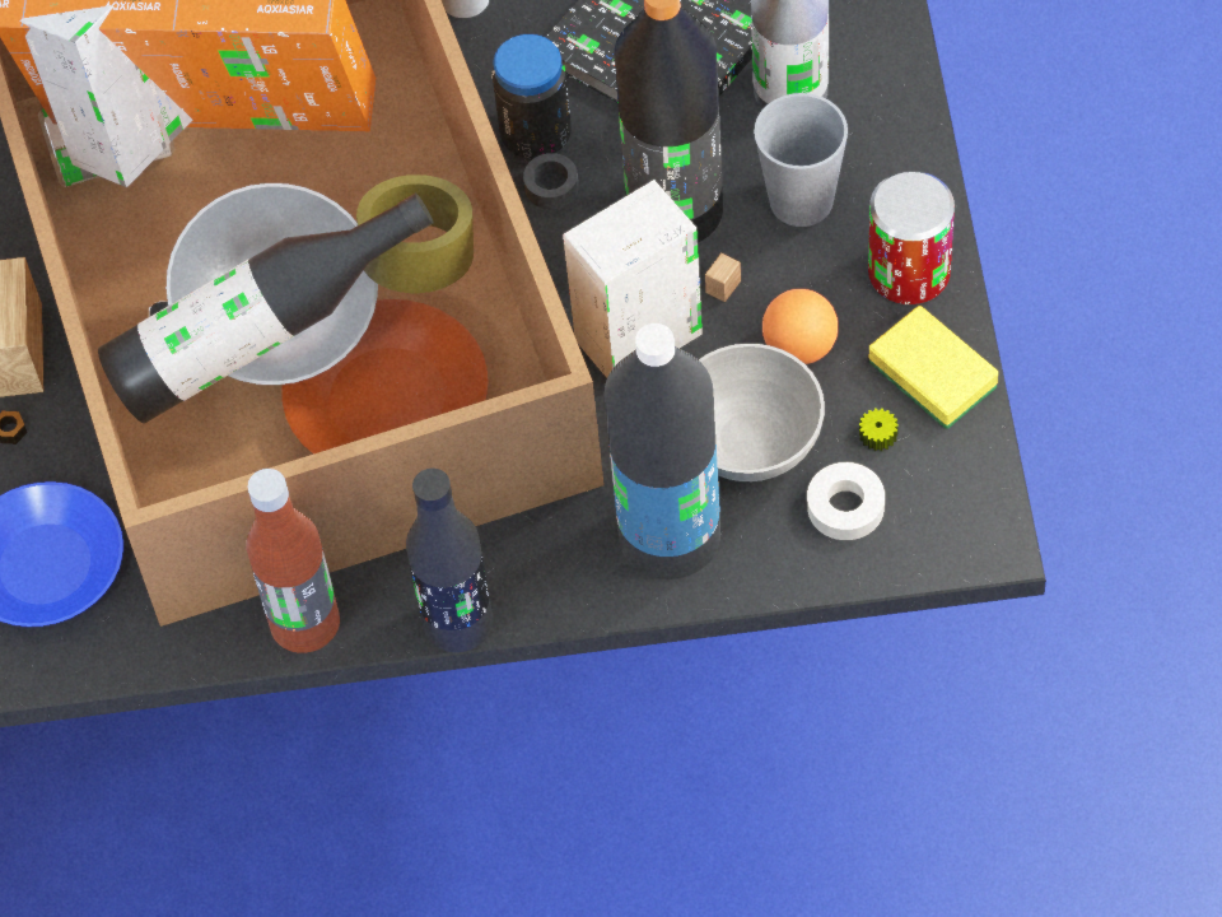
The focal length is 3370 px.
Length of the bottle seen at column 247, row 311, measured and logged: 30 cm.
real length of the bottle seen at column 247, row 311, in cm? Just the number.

30

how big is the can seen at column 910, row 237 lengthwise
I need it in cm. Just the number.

12

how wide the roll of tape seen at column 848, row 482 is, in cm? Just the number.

6

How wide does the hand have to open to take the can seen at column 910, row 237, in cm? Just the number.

7

